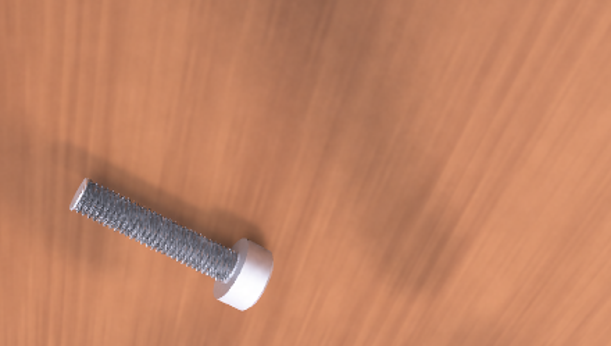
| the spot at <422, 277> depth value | 14 centimetres |
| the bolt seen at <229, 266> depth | 14 centimetres |
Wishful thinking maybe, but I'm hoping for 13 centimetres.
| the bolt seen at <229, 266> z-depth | 14 centimetres |
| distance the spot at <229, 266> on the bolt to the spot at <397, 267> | 3 centimetres |
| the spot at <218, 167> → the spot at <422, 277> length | 4 centimetres |
